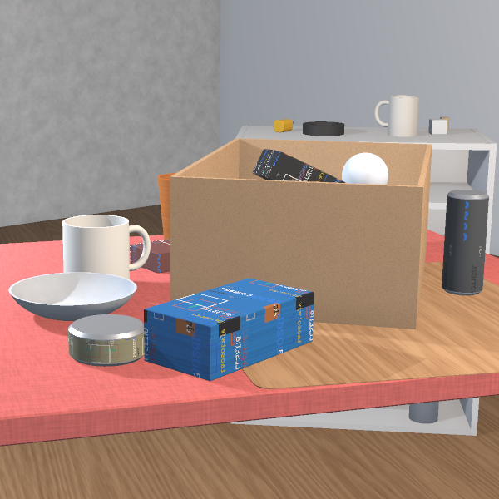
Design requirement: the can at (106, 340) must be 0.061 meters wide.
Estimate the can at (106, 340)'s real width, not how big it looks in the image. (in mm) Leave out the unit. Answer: 80
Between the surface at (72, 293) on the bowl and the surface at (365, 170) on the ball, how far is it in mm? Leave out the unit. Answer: 459
